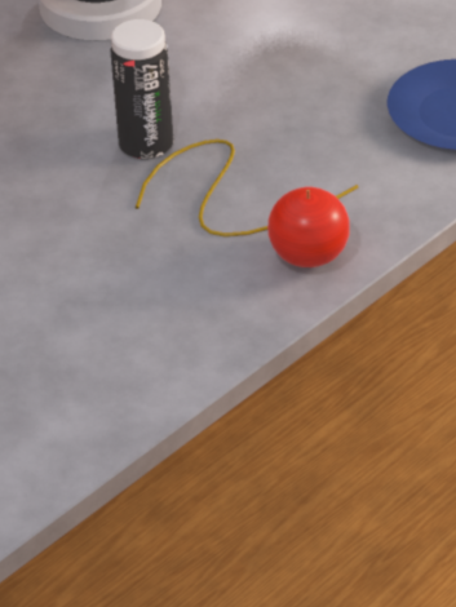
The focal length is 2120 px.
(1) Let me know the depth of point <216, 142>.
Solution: Seen from the camera, point <216, 142> lies at a depth of 230 centimetres.
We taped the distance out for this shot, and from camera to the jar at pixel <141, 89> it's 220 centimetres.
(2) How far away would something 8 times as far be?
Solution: That would be 1760 centimetres.
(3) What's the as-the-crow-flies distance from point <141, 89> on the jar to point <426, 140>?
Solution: The straight-line distance between point <141, 89> on the jar and point <426, 140> is 31 centimetres.
